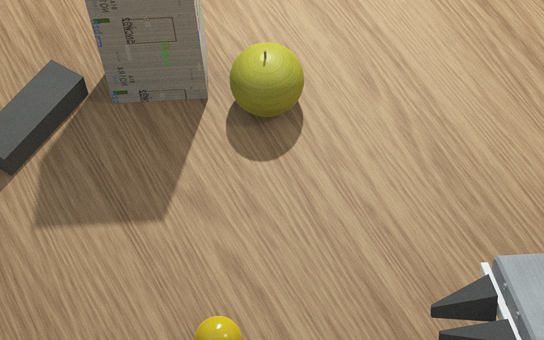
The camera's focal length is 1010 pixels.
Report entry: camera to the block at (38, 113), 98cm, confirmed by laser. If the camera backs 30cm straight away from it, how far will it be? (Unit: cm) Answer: 128cm
